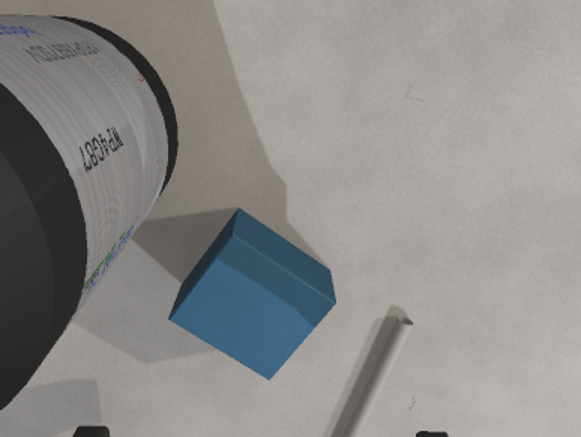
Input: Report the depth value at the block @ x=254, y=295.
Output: 14.5 cm, roughly.
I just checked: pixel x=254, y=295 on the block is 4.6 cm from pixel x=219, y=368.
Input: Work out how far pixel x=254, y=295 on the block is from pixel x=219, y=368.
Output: That's given as 4.6 cm.
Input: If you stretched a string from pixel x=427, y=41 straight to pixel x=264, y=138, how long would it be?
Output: It comes to 5 cm.
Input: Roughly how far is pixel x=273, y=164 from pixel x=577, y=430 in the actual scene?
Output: It comes to 14.1 cm.
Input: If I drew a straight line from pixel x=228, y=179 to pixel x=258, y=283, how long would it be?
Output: I get 3.2 cm.
